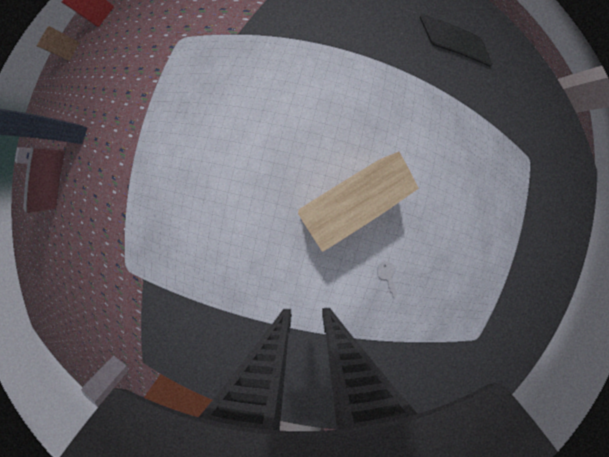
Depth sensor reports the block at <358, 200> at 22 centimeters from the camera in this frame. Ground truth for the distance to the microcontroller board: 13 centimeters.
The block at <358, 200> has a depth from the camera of 22 centimeters.
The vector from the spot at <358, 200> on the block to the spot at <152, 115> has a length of 35.1 centimeters.
